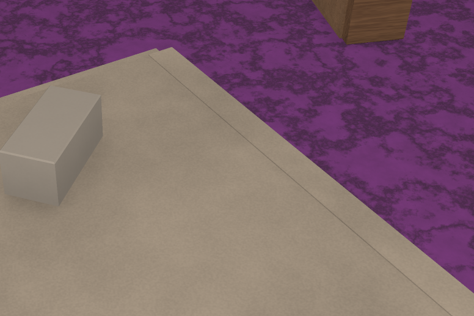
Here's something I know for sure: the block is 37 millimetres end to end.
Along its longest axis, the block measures 37 millimetres.
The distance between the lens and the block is 214 millimetres.
